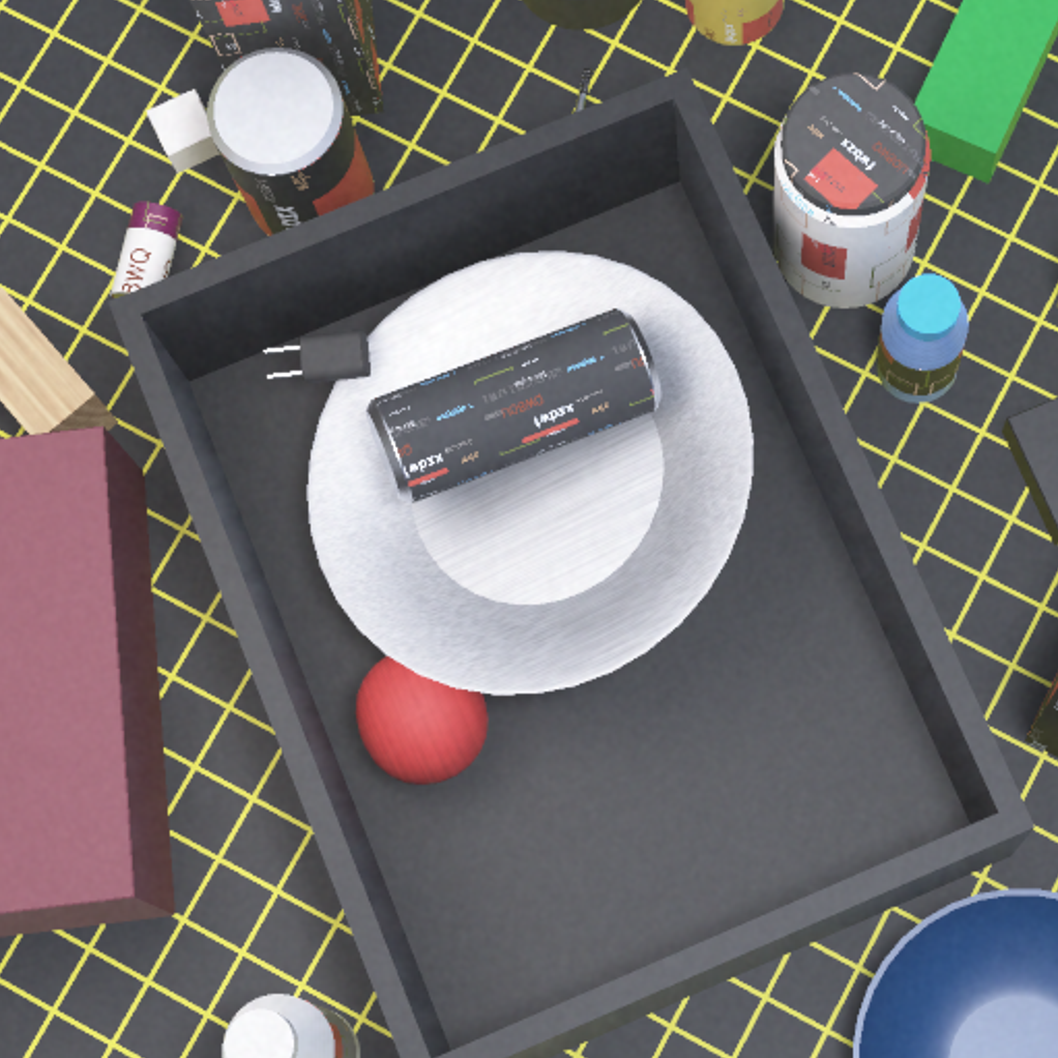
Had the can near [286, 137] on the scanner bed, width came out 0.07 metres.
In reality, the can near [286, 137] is 0.07 metres wide.
